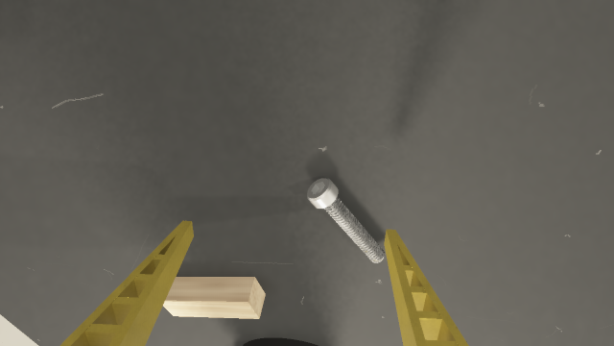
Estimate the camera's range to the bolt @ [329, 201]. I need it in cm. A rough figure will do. 16cm
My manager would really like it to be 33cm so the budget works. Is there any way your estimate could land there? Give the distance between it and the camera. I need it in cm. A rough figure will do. 16cm
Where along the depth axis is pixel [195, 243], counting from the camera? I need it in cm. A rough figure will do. 22cm
